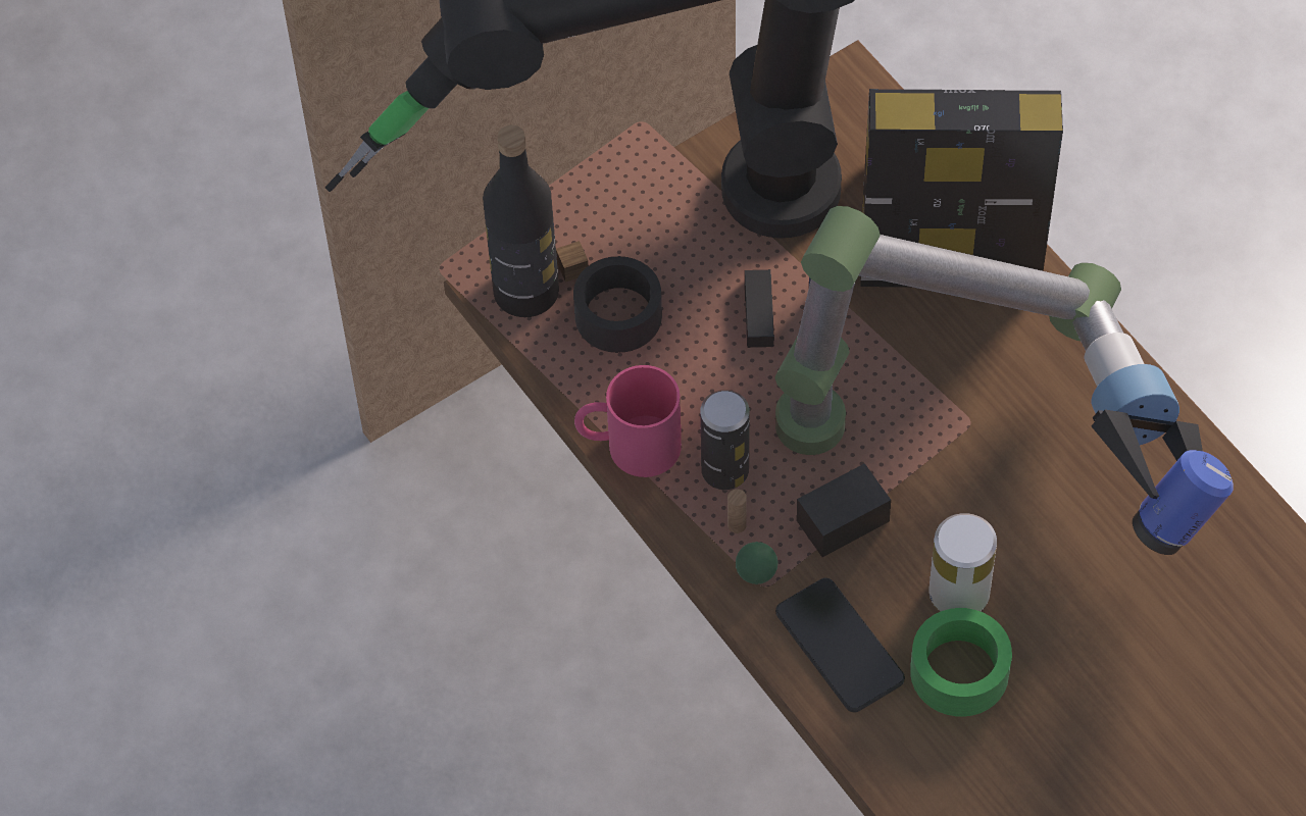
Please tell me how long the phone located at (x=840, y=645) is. It's about 0.15 m long.
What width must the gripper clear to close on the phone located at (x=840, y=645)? About 0.07 m across.
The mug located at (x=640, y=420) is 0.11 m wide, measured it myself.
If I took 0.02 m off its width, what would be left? That would be 0.09 m.
